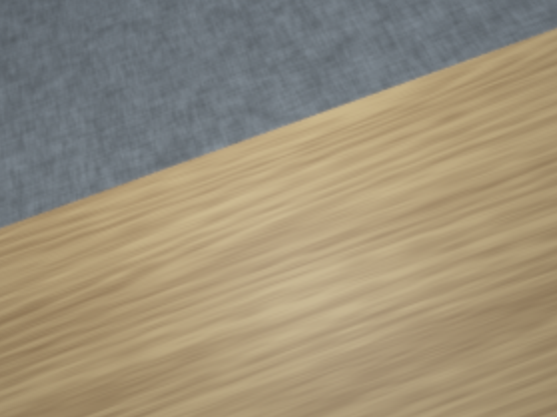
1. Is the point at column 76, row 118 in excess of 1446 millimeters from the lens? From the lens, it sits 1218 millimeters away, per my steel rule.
Nope.
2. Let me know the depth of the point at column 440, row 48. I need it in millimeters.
~1141 millimeters.
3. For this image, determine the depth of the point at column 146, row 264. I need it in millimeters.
~343 millimeters.
